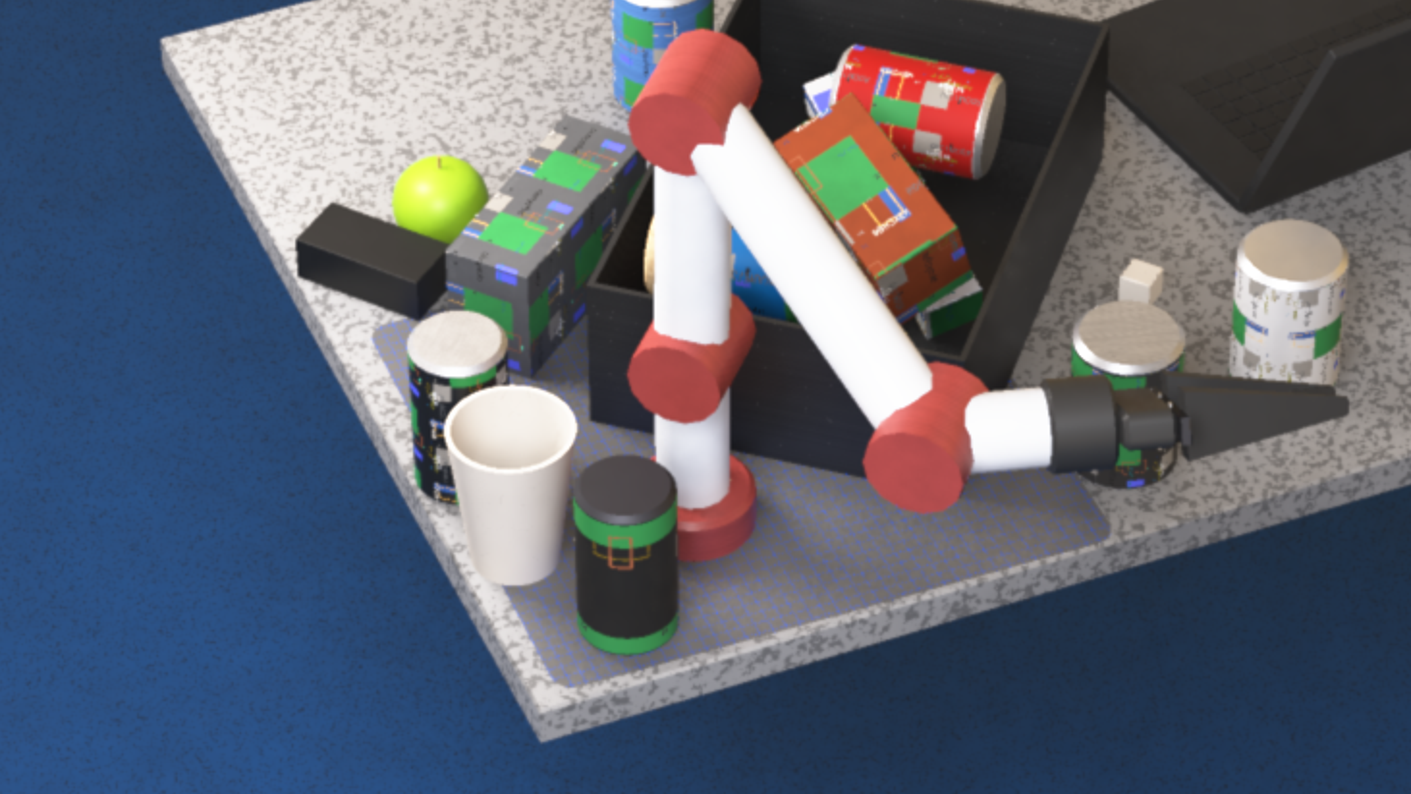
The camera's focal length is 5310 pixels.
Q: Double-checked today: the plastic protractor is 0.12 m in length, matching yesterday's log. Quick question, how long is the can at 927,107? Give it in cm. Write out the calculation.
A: Distance from the camera ≈ 363.0 cm
Opposite edges: (830, 94), (1000, 129)
Size in the image = √((1000 − 830)² + (129 − 94)²) = 174 px
True size = distance from the camera × size in the image / focal length = 363.0 × 174 / 5310 = 11.9 cm
